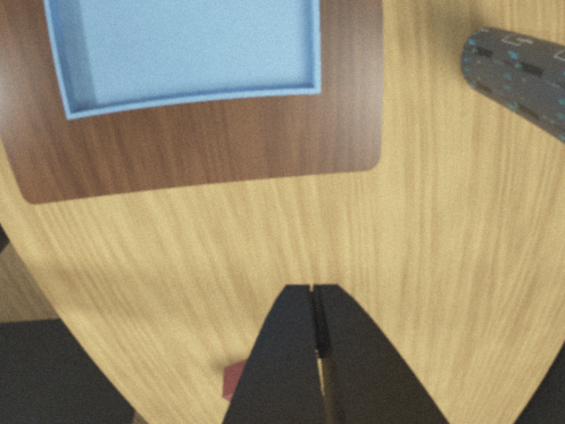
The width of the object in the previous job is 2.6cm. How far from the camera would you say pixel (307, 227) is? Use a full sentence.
Pixel (307, 227) sits 30.8cm from the camera.
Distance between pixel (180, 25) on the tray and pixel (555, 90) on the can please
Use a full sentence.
A straight line from pixel (180, 25) on the tray to pixel (555, 90) on the can would be 22.1cm long.
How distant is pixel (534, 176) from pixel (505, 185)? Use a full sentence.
Taking depth into account, pixel (505, 185) and pixel (534, 176) are 3.5cm apart.
